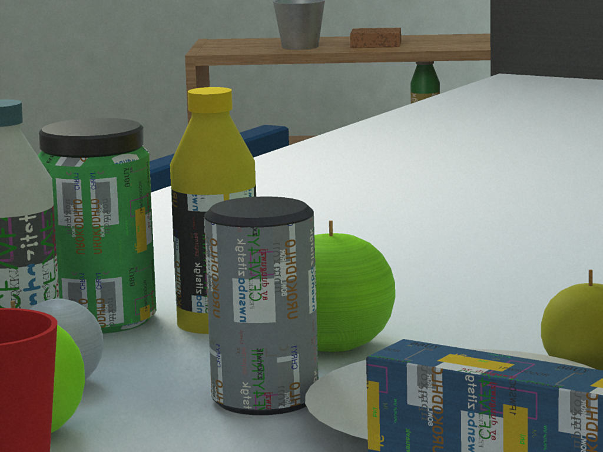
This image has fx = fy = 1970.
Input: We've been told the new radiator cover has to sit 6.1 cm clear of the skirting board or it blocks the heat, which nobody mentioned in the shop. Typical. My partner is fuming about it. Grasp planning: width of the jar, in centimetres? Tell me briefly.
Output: About 6.8 cm across.
